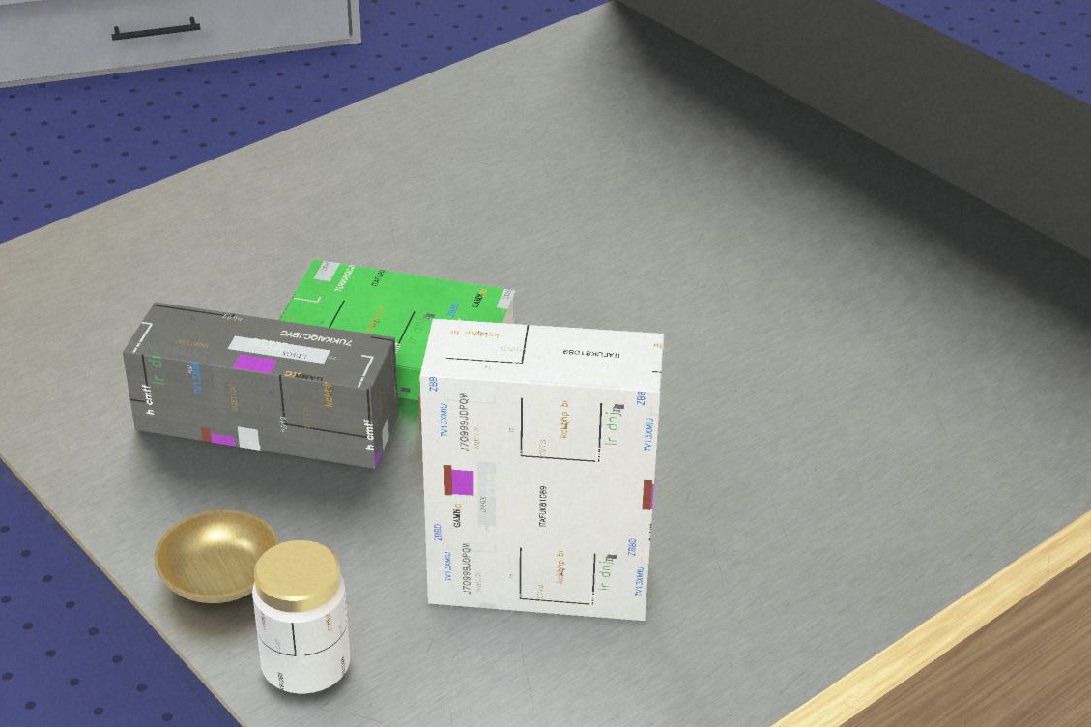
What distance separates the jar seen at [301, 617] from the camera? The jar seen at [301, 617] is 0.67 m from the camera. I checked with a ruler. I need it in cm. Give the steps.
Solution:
Distance ~ 67.0 cm (your figure)
No estimate is needed, so the answer is 67.0 cm.
